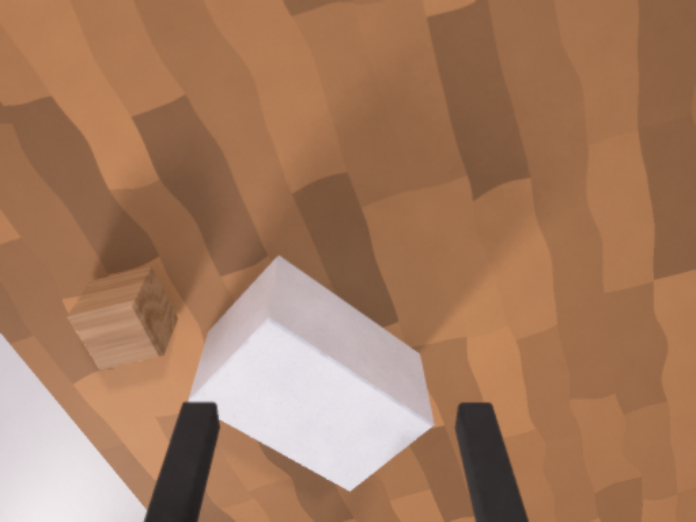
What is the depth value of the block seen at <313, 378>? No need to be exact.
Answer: 20cm
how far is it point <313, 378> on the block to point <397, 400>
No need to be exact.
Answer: 3cm
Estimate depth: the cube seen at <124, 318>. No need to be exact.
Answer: 21cm
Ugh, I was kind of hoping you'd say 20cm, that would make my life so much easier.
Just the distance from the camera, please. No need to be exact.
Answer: 21cm
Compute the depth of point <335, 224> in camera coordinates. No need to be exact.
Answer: 22cm
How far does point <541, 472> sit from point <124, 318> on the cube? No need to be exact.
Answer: 21cm
